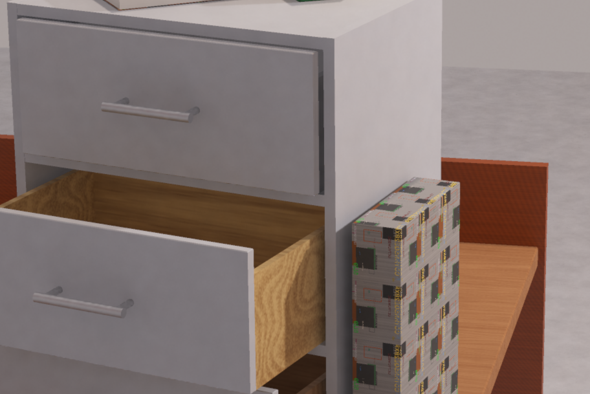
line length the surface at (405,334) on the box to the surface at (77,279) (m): 0.35
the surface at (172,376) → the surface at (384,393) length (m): 0.24
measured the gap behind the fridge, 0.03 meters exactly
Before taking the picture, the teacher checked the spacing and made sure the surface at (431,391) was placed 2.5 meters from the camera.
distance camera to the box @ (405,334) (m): 2.4
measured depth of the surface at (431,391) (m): 2.5
